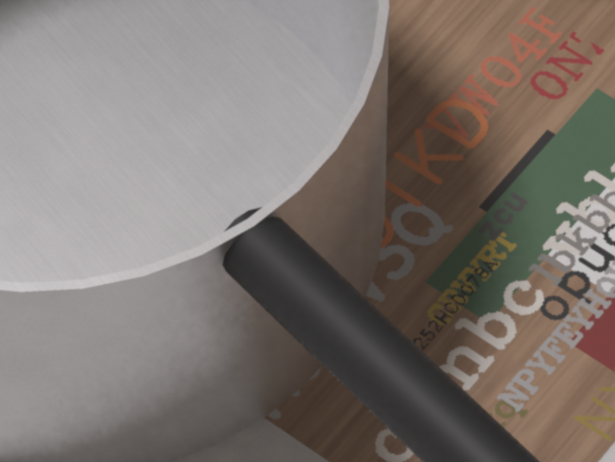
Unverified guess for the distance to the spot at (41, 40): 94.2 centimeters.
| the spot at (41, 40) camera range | 123.5 centimeters |
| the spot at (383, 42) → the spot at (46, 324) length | 12.9 centimeters |
